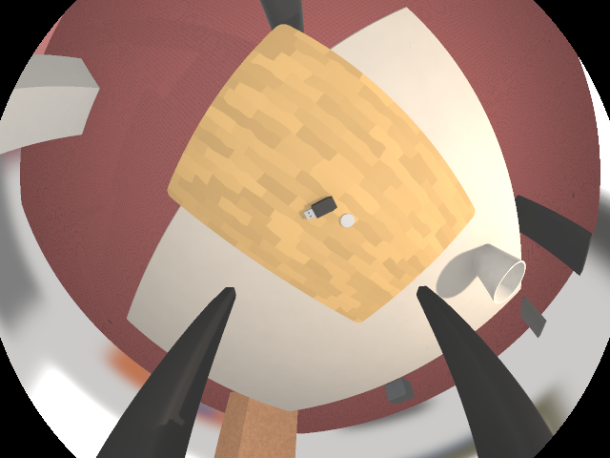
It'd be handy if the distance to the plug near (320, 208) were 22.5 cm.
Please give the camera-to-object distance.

25.7 cm

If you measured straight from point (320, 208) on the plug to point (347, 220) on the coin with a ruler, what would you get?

4.2 cm

